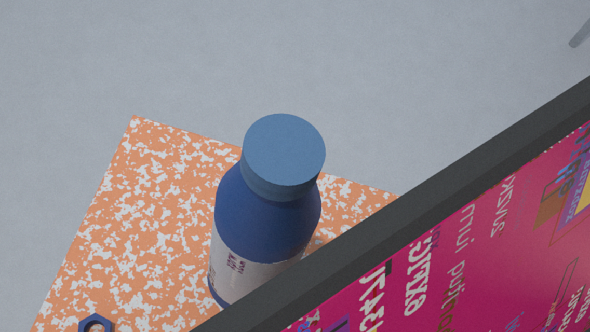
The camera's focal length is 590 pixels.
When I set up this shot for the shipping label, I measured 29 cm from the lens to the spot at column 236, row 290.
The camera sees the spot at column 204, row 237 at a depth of 34 cm.
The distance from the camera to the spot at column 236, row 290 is 29 cm.
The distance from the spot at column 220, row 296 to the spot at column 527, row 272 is 16 cm.
